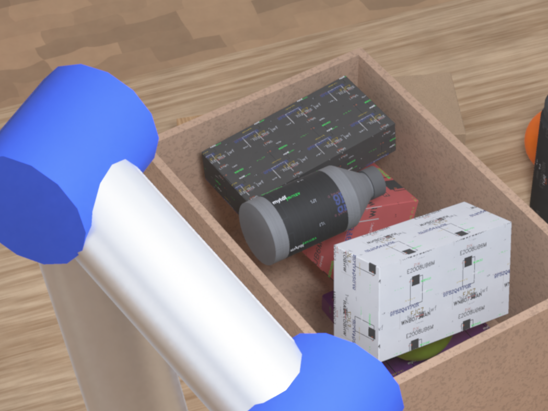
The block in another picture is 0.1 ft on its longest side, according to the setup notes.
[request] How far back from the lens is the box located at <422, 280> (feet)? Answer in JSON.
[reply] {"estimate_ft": 5.9}
